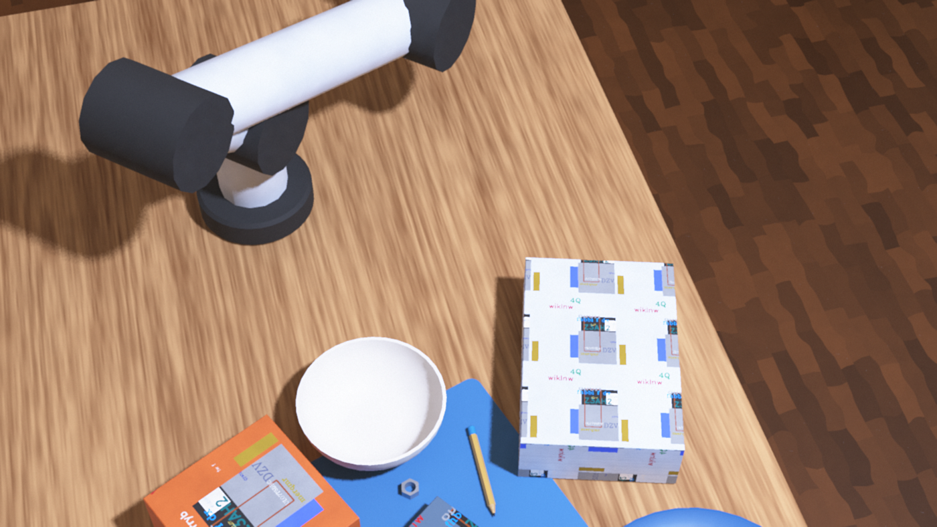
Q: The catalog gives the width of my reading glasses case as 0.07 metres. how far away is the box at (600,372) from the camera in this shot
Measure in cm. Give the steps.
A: Physical size ≈ 15.1 cm
Edge pixels: (521, 368), (679, 372)
Apparent size = √((679 - 521)² + (372 - 368)²) = 158 px
Focal length ≈ 1320 px
Distance = focal length · physical size / apparent size = 1320 · 15.1 / 158 = 126.2 cm
